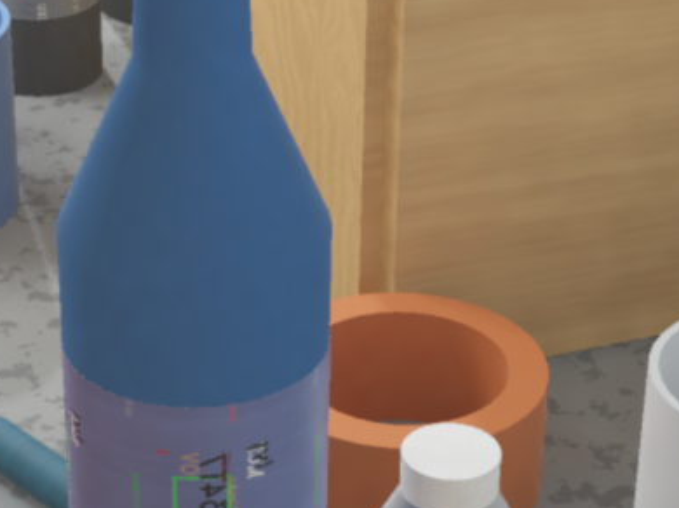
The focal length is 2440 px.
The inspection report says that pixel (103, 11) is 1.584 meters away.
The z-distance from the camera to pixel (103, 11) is 1.584 meters.
